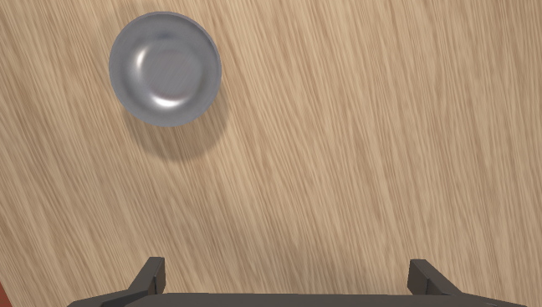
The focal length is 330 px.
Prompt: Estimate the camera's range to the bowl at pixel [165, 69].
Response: 38 cm.

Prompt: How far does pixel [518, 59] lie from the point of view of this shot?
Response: 42 cm.

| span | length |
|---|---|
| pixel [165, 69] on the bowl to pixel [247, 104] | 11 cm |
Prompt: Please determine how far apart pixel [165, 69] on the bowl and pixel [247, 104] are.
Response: 11 cm.

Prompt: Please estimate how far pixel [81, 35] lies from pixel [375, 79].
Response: 36 cm.

